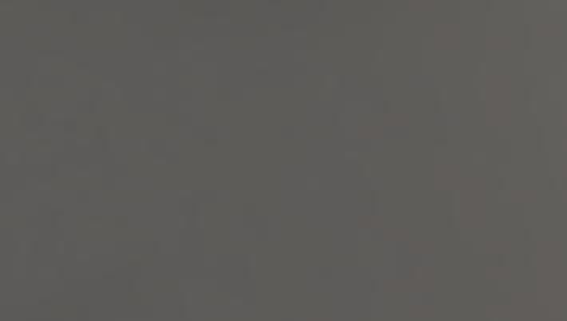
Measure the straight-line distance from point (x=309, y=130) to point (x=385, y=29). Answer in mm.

The vector from point (x=309, y=130) to point (x=385, y=29) has a length of 30 mm.

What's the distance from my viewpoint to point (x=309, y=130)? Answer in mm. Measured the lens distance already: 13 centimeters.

The distance between the lens and point (x=309, y=130) is 130 mm.

